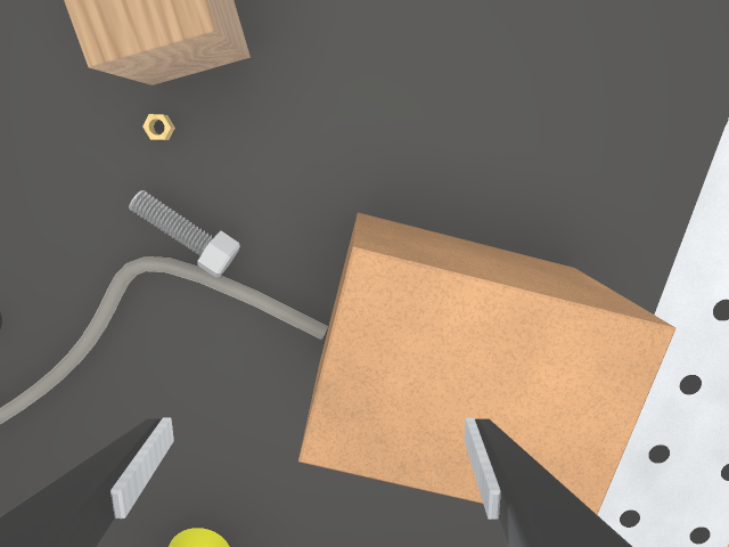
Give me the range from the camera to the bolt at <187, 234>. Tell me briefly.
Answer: Somewhere near 20.9 centimetres.
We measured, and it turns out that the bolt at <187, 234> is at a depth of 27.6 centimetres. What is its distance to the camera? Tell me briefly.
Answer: Based on your figure, 27.6 centimetres.
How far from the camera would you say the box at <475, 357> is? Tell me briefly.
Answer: 19.9 centimetres from the camera.
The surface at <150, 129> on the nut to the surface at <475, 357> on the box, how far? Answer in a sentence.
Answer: It comes to 20.2 centimetres.
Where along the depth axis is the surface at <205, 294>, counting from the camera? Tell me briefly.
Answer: Depth: 30 centimetres.
